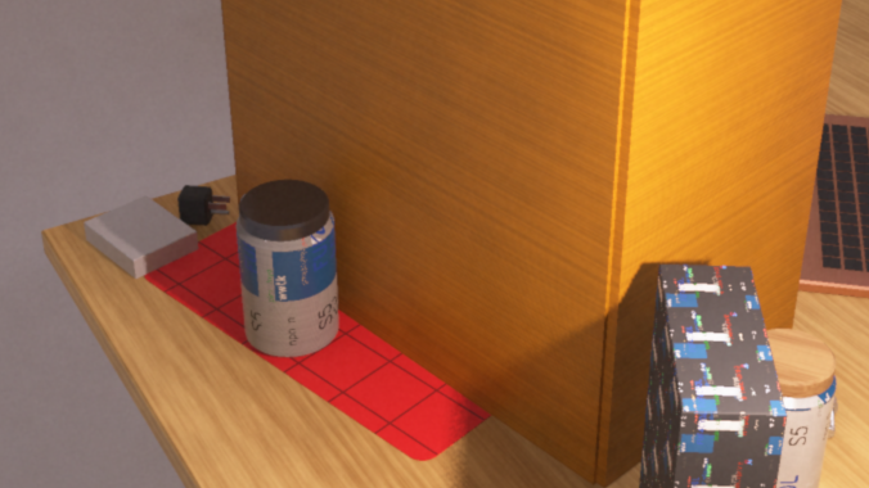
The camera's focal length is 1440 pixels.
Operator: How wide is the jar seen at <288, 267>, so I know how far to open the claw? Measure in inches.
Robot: 3 inches.
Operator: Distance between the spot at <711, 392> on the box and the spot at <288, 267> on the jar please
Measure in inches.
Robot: 16 inches.
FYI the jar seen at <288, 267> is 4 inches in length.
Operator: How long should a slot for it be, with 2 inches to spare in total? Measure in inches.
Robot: 6 inches.
